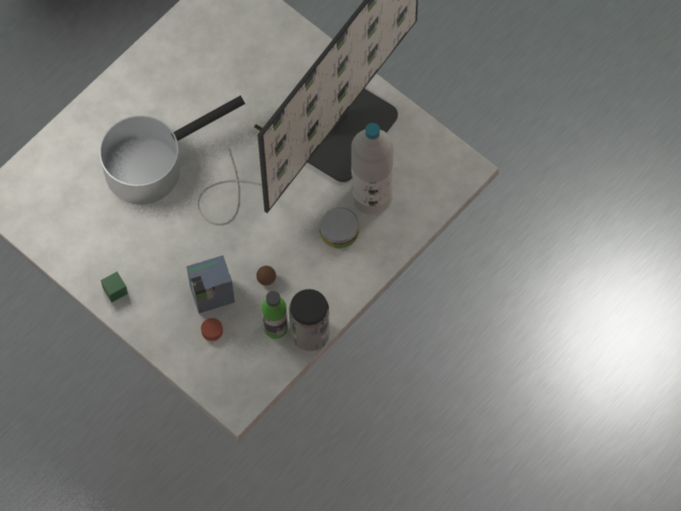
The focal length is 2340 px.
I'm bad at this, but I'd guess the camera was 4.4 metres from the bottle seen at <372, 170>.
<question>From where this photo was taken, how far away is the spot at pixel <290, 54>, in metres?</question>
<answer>The camera is 5.23 metres from the spot at pixel <290, 54>.</answer>
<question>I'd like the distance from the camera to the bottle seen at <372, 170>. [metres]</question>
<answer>Estimated at 4.87 metres.</answer>
